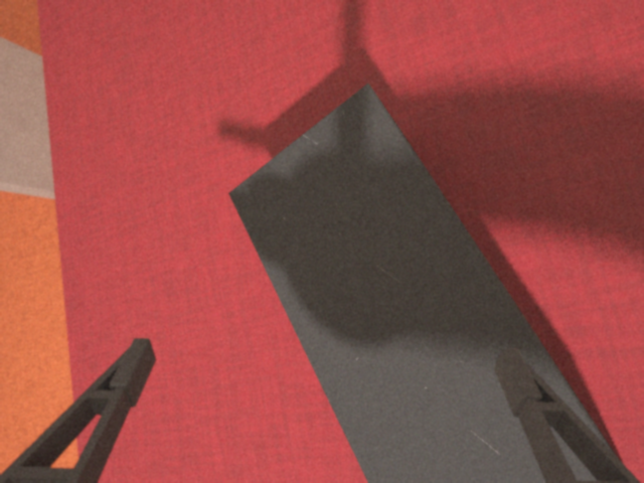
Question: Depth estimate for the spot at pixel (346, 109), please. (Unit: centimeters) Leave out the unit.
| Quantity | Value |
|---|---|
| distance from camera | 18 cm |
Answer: 18

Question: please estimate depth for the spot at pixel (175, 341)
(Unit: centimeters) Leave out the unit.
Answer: 30.9

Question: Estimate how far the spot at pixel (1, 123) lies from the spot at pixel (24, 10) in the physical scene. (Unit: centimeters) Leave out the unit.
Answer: 112.4

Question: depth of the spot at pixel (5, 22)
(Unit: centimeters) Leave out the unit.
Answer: 183.3

